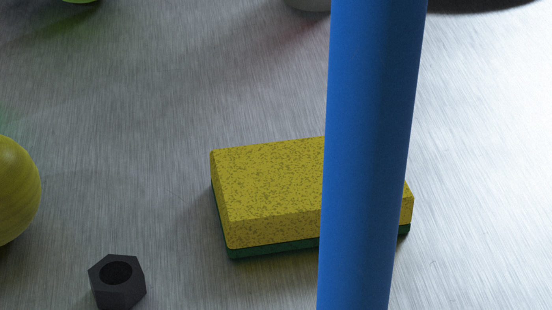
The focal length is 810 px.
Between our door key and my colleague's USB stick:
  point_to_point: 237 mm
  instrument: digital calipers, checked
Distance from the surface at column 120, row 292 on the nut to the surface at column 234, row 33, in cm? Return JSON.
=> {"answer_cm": 28.7}
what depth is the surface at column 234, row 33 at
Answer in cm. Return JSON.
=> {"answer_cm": 63.2}
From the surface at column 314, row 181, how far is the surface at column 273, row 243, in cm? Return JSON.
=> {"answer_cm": 4.2}
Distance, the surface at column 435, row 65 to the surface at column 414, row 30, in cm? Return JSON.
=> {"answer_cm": 40.4}
